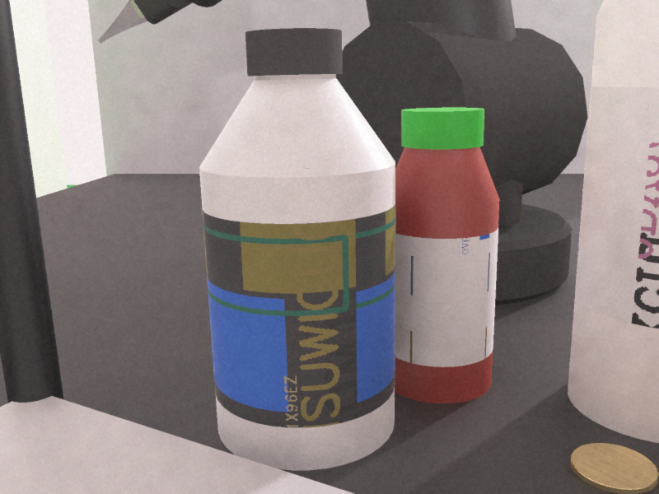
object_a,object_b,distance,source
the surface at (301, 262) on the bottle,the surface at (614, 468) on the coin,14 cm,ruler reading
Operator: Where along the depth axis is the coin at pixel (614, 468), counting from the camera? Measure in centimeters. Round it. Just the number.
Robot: 24
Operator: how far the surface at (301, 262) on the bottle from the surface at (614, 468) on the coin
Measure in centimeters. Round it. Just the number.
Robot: 14
